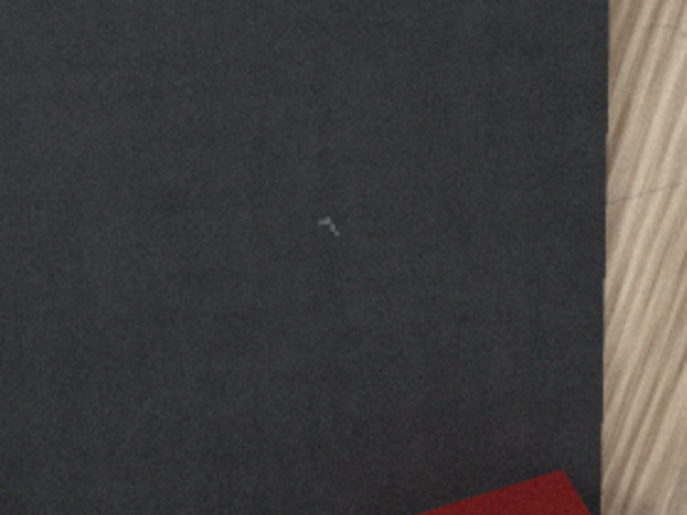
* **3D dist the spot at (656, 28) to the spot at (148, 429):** 118mm.
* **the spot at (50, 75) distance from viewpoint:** 155mm.
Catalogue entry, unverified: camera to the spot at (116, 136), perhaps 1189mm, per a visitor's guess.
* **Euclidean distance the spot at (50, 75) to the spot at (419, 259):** 72mm.
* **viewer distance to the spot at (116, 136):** 156mm.
